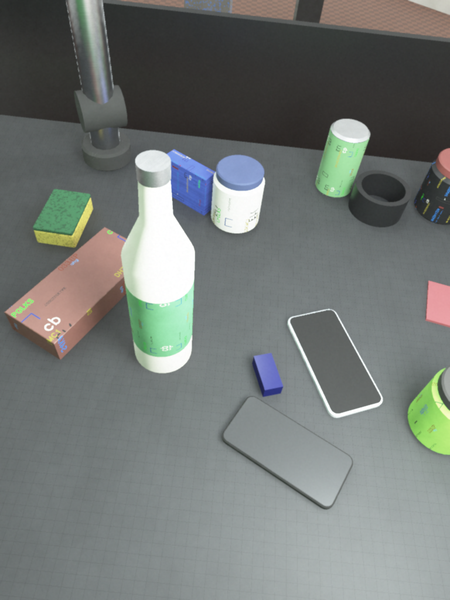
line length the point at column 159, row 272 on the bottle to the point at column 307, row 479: 29 centimetres.
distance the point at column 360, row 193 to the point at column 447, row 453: 43.3 centimetres.
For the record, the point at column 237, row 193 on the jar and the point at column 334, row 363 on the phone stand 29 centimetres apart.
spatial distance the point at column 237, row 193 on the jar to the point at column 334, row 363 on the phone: 29 centimetres.
